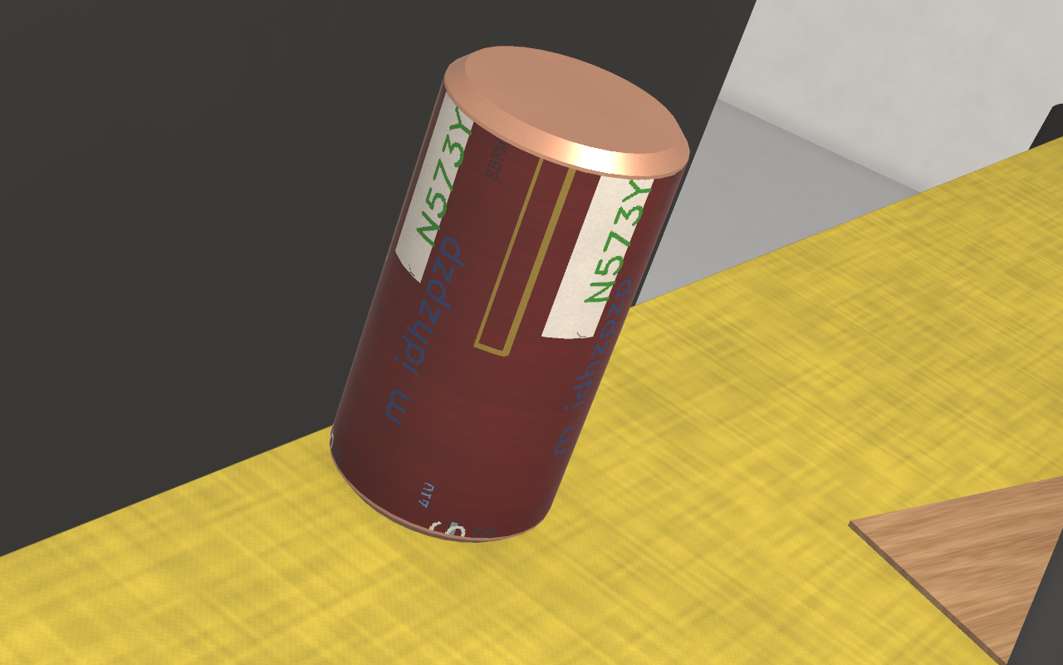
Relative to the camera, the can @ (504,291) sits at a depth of 45.7 centimeters.
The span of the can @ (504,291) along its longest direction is 13.3 centimeters.
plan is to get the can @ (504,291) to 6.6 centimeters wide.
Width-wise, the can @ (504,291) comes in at 6.4 centimeters.
